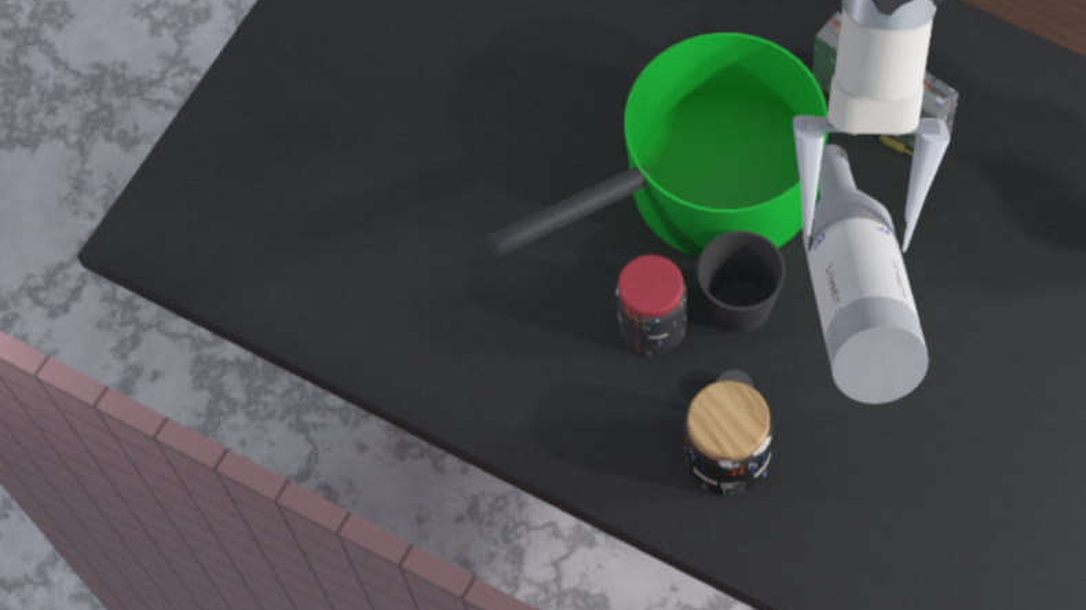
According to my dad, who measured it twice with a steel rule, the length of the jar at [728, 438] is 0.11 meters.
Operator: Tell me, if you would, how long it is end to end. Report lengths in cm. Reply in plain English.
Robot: 11 centimetres end to end.
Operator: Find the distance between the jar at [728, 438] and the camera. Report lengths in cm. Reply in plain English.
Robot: That's 208 centimetres.
